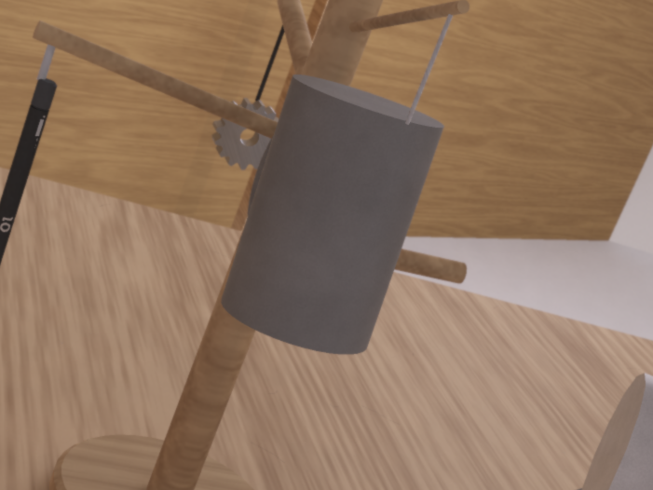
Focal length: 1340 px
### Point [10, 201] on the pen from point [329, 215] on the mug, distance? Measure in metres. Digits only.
0.157

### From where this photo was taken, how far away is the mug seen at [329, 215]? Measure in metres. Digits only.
0.523

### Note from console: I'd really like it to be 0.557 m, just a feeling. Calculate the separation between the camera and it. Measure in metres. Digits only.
0.523

